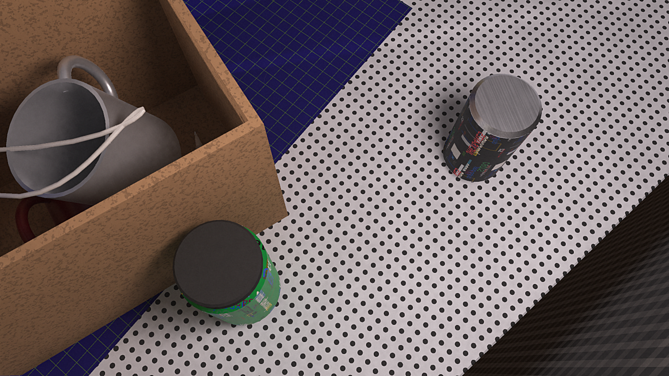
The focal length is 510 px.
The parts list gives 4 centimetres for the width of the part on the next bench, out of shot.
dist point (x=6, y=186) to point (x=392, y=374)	45.4 centimetres
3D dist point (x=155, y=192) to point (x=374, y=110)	31.9 centimetres
